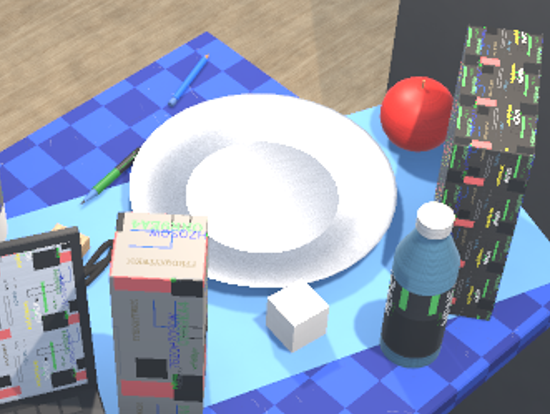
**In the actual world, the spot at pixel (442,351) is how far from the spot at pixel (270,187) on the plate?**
0.253 m

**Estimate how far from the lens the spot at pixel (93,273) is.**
1.271 m

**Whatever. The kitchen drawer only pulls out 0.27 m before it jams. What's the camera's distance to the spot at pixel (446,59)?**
1.817 m

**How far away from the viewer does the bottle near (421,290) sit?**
1.141 m

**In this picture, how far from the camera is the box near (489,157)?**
1.113 m

